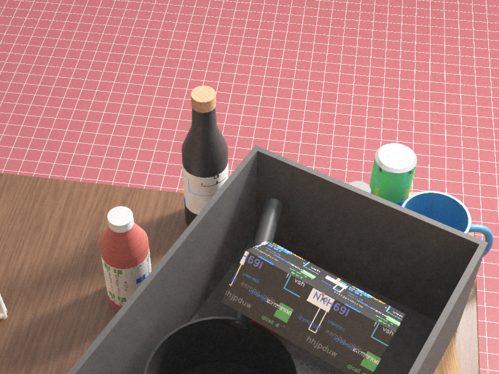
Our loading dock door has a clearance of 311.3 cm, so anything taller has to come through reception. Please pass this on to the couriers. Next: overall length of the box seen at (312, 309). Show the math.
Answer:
Distance ≈ 93.5 cm
Opposite edges: (237, 267), (385, 349)
Apparent size = sqrt((385 - 237)^2 + (349 - 267)^2) = 169 px
Focal length ≈ 900 px
Real size = distance * apparent size / focal length = 93.5 * 169 / 900 = 17.6 cm
